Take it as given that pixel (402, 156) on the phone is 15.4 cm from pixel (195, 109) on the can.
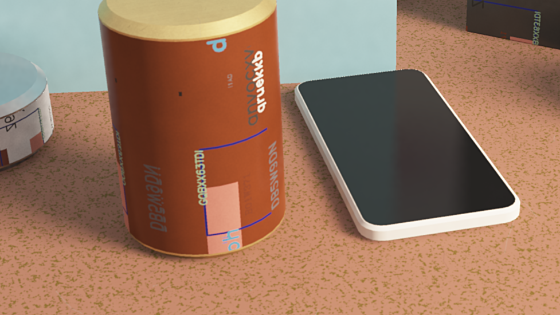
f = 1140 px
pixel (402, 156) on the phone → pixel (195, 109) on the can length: 15.4 cm
